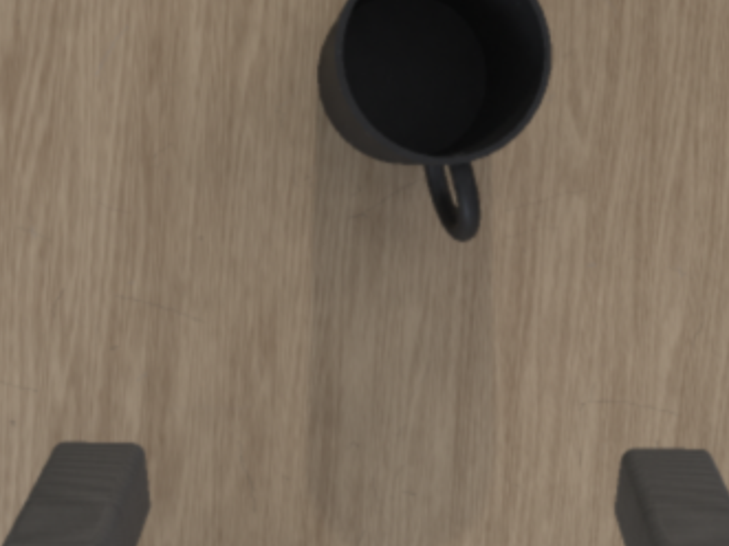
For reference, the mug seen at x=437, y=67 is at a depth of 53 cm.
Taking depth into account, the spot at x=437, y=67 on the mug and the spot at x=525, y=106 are 10.5 cm apart.
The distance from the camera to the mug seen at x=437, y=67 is 53 cm.
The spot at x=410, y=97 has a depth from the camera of 53 cm.
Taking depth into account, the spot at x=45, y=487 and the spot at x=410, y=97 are 41.3 cm apart.
